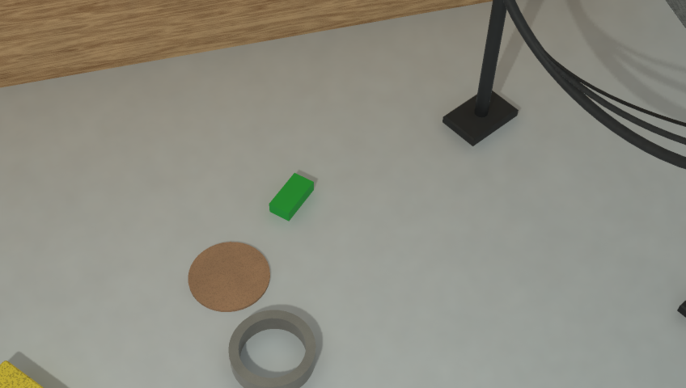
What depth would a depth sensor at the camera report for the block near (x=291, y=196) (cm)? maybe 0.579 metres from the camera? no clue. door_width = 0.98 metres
121.6
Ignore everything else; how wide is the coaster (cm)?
9.9
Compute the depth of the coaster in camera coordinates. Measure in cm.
115.6
